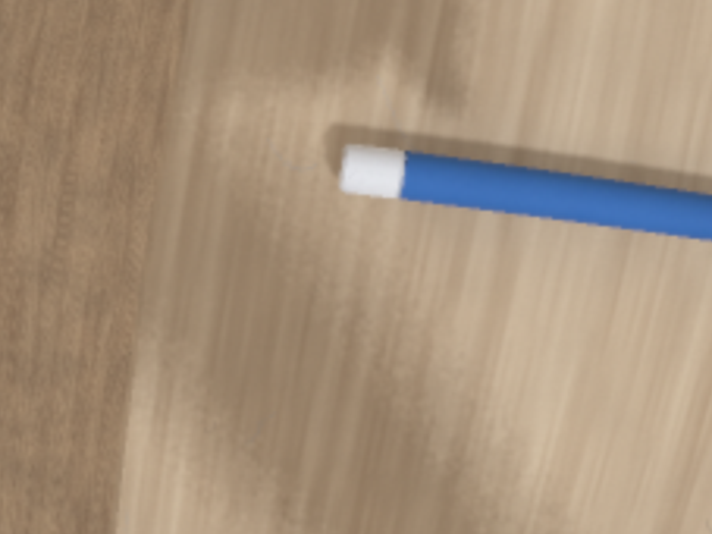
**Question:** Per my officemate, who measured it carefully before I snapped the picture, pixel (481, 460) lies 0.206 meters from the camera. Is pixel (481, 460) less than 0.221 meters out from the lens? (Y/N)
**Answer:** Y.

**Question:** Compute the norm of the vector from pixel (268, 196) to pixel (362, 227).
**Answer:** About 0.021 meters.

